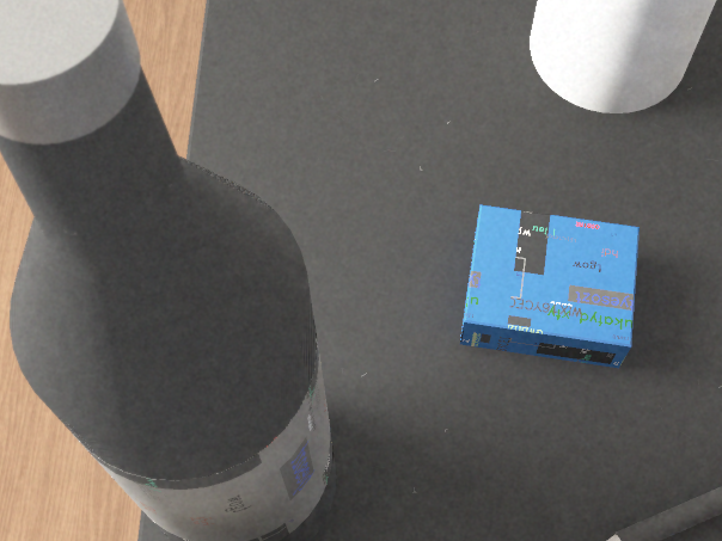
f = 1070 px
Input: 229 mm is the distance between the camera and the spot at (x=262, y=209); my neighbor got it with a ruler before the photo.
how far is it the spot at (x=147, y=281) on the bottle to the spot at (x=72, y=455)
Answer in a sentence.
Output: Measured in 3D, the distance from the spot at (x=147, y=281) on the bottle to the spot at (x=72, y=455) is 1076 mm.
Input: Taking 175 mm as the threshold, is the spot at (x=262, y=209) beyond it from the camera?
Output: Yep.
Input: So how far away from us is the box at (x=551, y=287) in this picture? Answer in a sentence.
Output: The range from the camera to the box at (x=551, y=287) is 379 mm.
